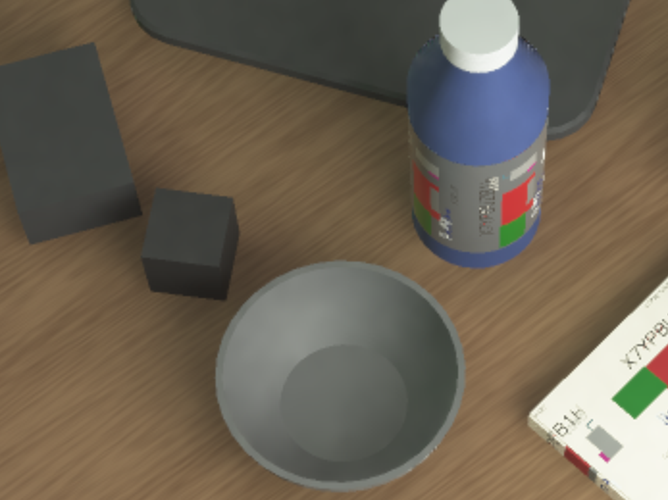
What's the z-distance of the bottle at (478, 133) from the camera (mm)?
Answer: Its depth is about 894 mm.
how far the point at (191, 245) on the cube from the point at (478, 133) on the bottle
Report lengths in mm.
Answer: 144 mm
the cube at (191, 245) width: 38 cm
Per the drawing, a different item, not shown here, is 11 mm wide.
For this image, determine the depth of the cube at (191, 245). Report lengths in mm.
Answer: I'd estimate 962 mm.
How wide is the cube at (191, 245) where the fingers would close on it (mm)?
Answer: Roughly 38 mm. The 38 cm figure must have the wrong number or unit.
